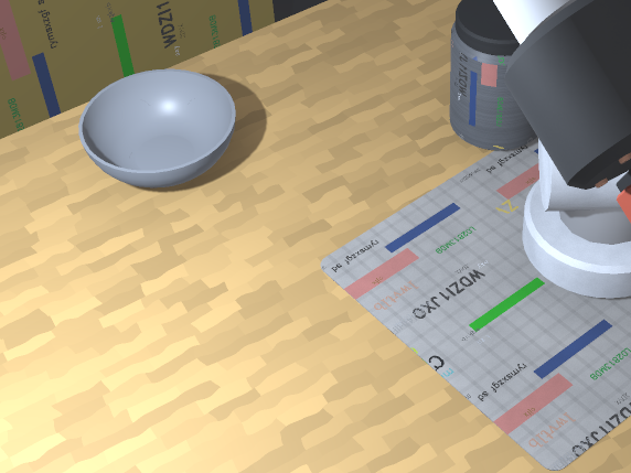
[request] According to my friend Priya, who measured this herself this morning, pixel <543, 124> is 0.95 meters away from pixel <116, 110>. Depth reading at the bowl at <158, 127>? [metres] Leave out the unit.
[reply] 1.515
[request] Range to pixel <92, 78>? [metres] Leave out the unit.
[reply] 3.168
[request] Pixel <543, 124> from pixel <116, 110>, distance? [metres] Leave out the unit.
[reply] 0.95
